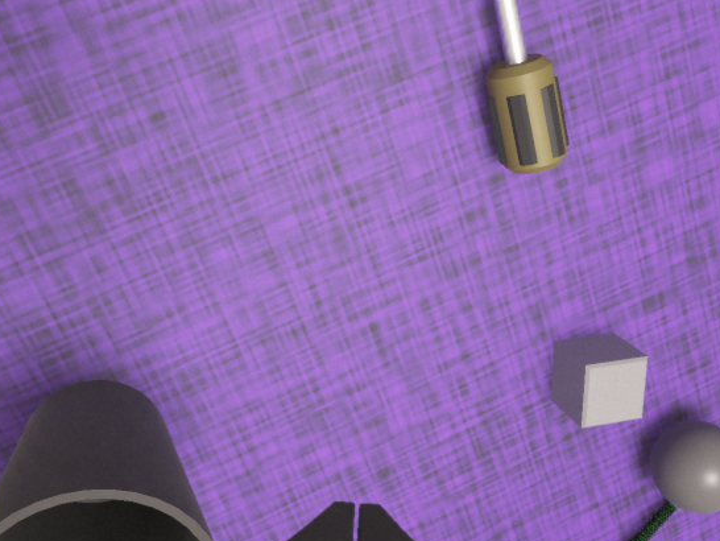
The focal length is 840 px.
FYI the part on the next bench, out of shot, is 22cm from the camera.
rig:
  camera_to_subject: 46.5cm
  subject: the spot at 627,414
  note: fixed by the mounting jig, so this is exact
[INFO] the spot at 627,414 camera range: 46.5cm
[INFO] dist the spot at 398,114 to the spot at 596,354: 17.2cm
